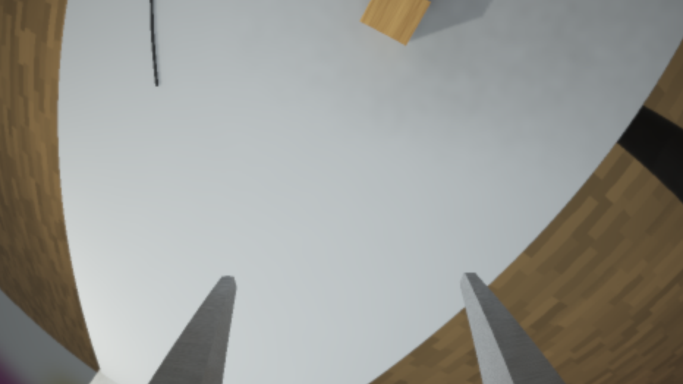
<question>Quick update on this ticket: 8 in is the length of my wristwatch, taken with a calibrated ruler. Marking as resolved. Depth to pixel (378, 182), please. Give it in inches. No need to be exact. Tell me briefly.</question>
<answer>Close to 12 in.</answer>
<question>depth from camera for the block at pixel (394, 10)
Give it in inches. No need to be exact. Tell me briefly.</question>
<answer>About 8 in from the camera.</answer>
